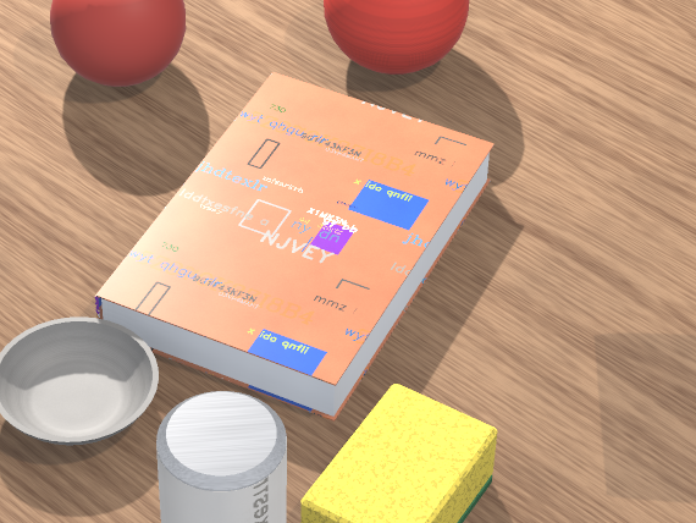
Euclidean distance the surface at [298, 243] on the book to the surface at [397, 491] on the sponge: 179 millimetres
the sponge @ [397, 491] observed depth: 973 millimetres
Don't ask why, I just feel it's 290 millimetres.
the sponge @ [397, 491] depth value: 973 millimetres
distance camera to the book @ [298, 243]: 1103 millimetres
